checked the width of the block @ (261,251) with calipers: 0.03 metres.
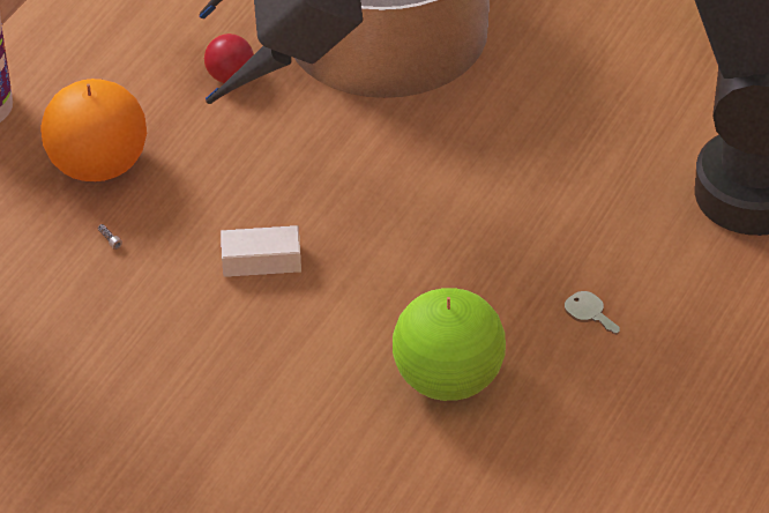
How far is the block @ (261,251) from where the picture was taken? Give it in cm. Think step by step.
True size ≈ 3.0 cm (your figure)
Opposite edges: (259, 228), (262, 273)
Size in the image = sqrt((262 - 259)^2 + (273 - 228)^2) = 45 px
Focal length ≈ 2850 px
Distance = focal length * true size / size in the image = 2850 * 3.0 / 45 = 190.0 cm
